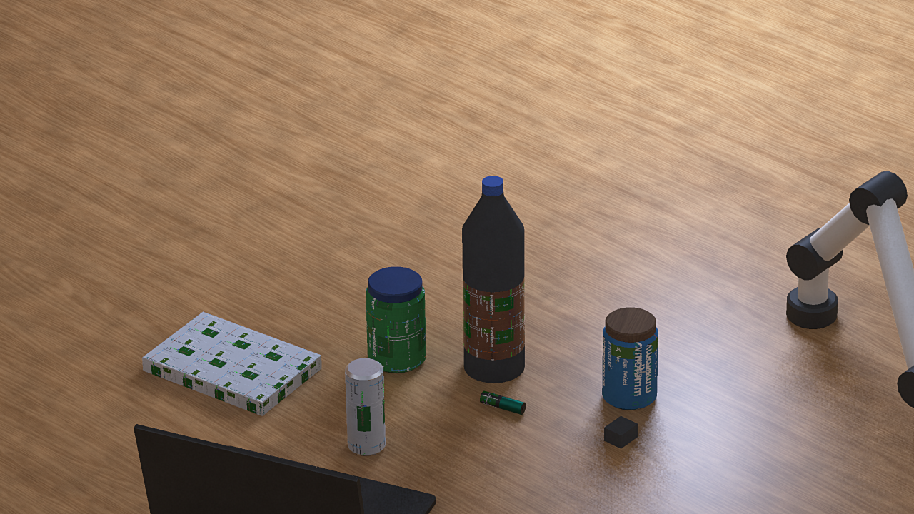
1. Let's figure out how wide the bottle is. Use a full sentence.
For the bottle, the width is 0.09 m.
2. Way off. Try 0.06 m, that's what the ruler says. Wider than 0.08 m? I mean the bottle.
nope
